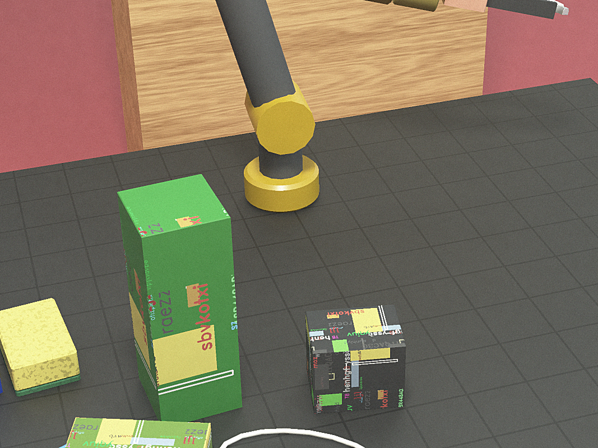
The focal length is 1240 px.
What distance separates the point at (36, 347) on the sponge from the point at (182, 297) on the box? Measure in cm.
18.7 cm.

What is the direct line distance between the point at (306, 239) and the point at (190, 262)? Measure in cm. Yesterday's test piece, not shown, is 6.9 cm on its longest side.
34.1 cm.

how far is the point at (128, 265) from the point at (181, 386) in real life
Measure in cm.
11.3 cm.

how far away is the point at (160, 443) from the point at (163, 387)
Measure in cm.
24 cm.

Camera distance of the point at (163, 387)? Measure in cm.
105.2 cm.

